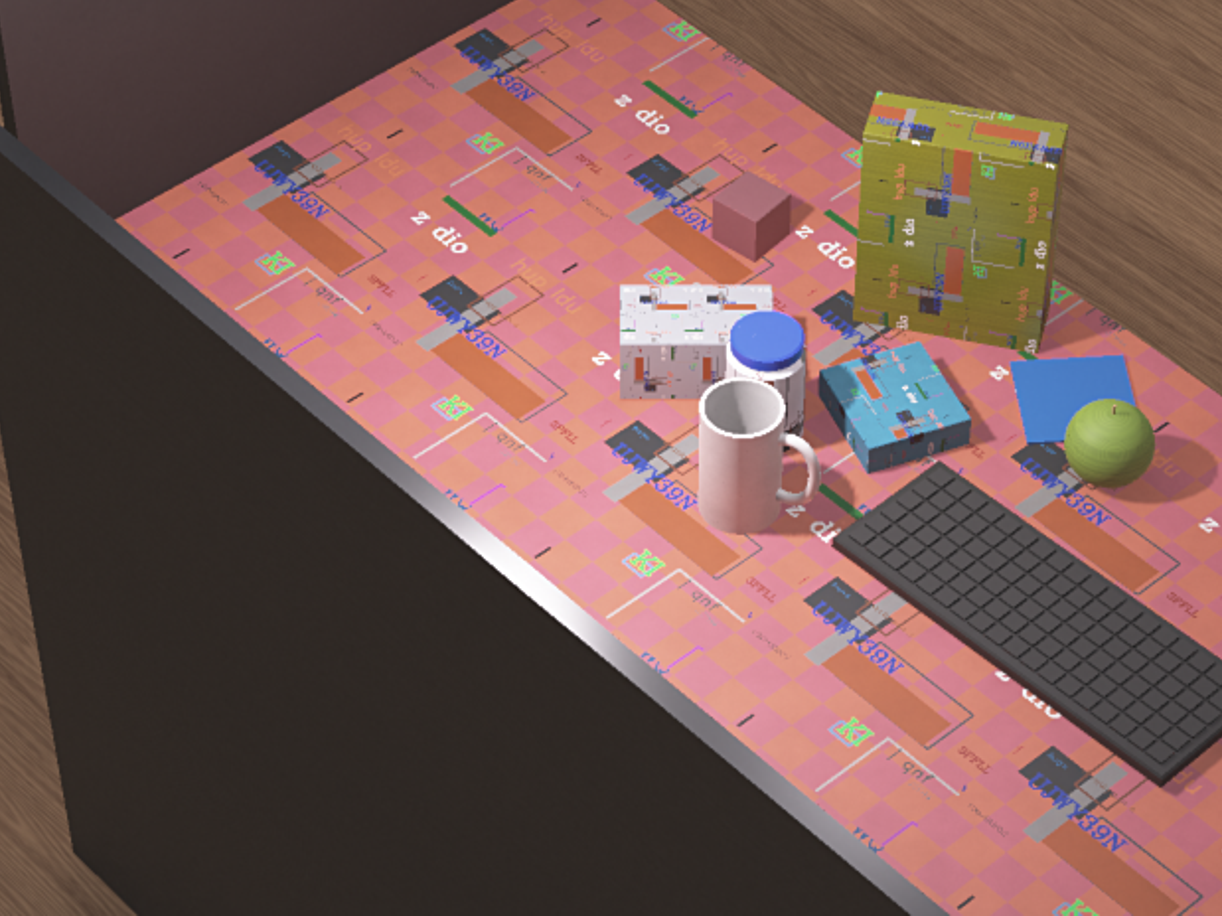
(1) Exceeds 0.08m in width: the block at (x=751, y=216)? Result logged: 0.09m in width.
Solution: yes
